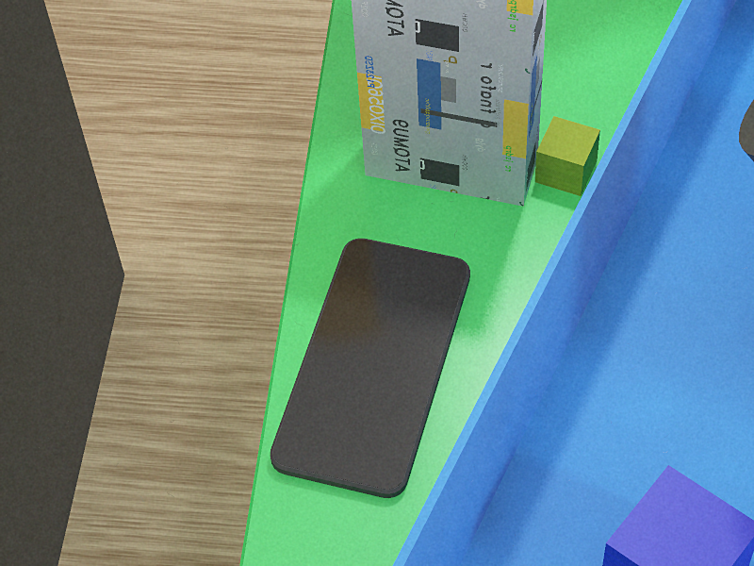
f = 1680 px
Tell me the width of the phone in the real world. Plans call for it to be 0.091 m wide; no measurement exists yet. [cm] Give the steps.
Depth: about 93.1 cm
Opposite edges: (308, 346), (436, 386)
Apparent span = sqrt((436 - 308)^2 + (386 - 346)^2) = 134 px
Physical span = depth * apparent span / focal length = 93.1 * 134 / 1680 = 7.4 cm
